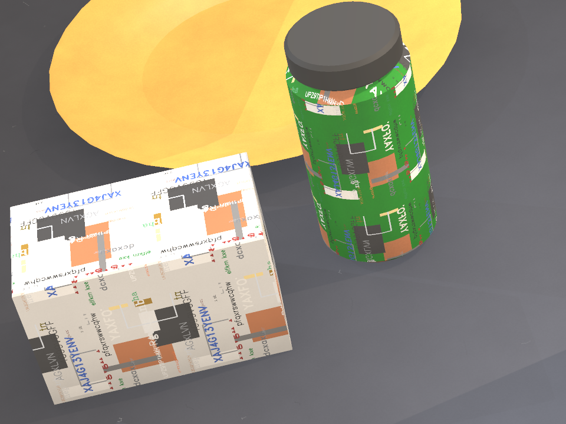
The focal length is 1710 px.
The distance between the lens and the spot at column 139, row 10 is 108 cm.
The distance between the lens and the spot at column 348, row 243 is 87 cm.
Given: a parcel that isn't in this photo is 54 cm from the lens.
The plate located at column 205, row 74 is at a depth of 103 cm.
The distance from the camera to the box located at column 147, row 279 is 80 cm.
